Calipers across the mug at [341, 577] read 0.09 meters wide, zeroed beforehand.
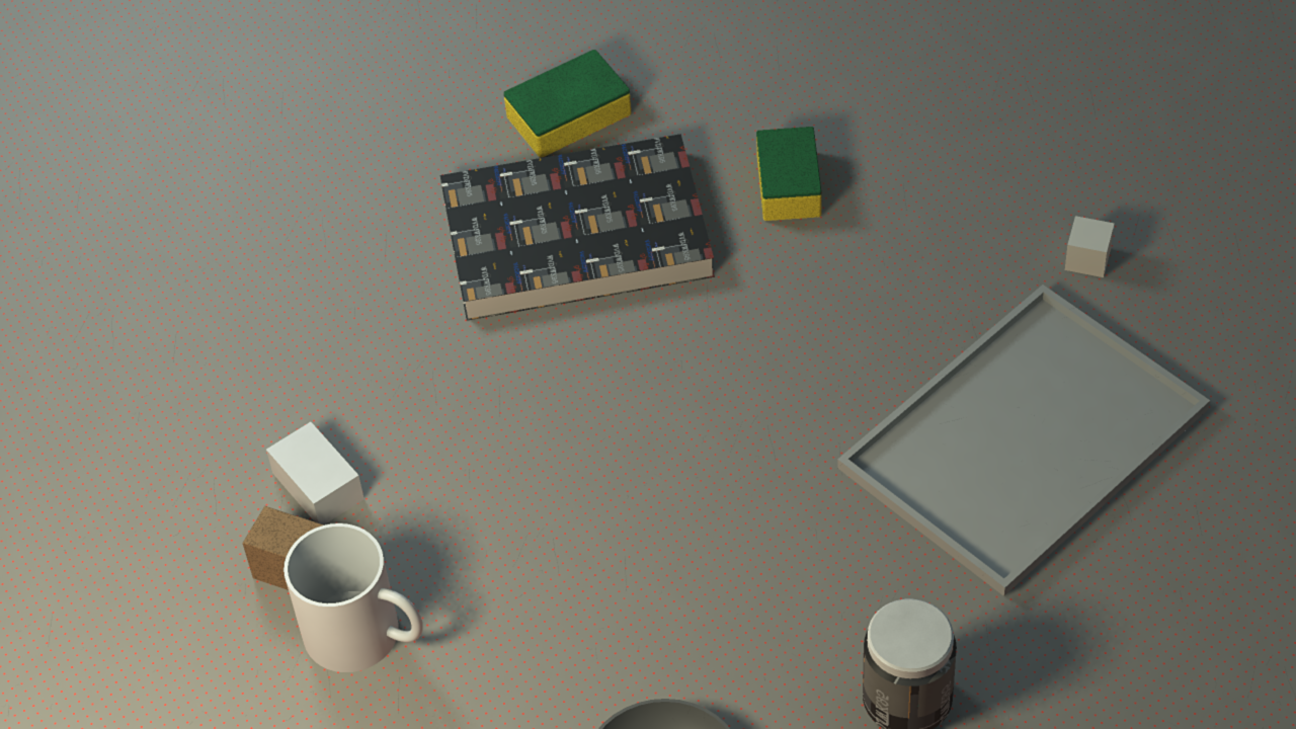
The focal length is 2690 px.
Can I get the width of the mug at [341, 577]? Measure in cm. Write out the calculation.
Physical size ≈ 9.0 cm (as stated)
So the width is 9.0 cm.
